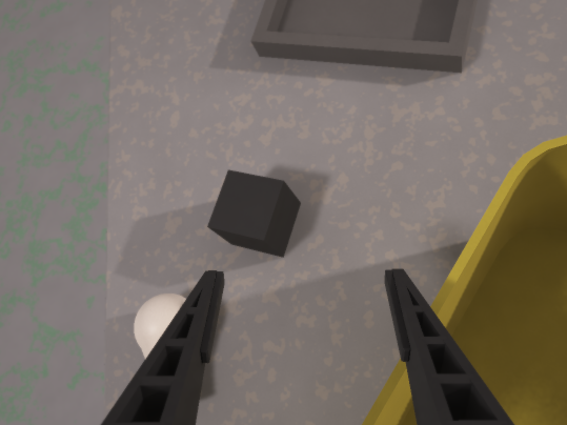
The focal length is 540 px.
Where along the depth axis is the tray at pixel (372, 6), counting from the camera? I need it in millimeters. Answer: Approximately 299 millimeters.
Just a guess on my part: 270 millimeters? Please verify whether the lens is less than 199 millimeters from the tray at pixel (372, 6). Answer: No
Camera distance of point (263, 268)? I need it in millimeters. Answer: I'd estimate 269 millimeters.
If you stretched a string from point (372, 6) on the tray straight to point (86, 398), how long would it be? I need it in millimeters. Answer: ~955 millimeters
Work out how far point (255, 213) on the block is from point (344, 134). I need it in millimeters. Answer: I get 69 millimeters.
